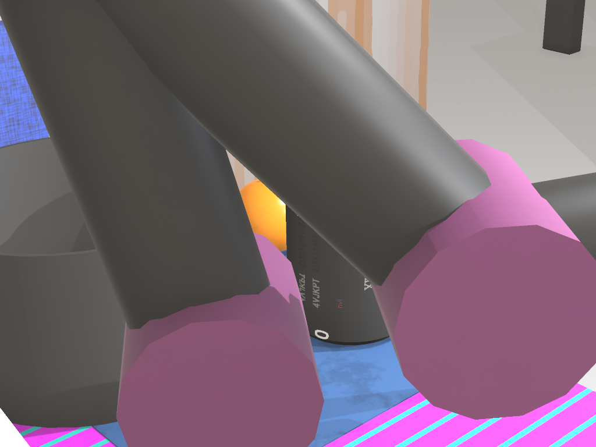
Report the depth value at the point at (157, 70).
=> 0.372 m
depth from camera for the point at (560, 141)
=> 2.839 m
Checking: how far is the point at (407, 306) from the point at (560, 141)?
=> 2.569 m
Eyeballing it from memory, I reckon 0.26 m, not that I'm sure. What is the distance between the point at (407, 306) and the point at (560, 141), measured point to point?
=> 2.569 m
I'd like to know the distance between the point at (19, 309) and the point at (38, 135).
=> 0.592 m
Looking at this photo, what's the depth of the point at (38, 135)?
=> 1.137 m
